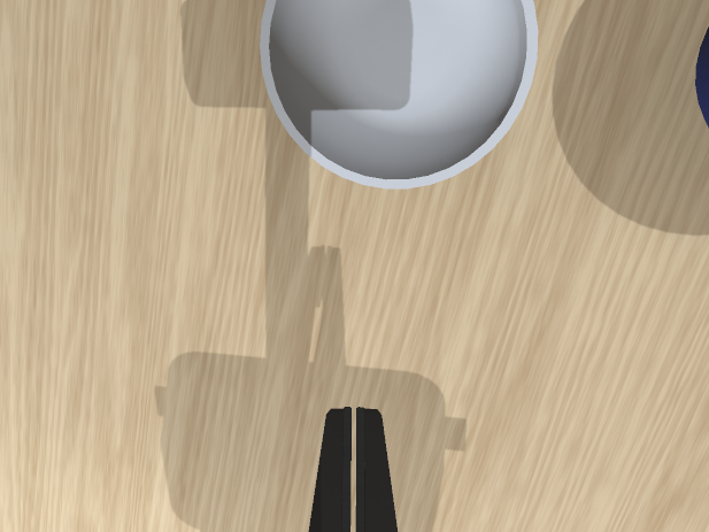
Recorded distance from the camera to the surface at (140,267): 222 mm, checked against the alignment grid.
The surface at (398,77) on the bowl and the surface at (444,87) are 12 mm apart.
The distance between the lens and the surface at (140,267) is 222 mm.
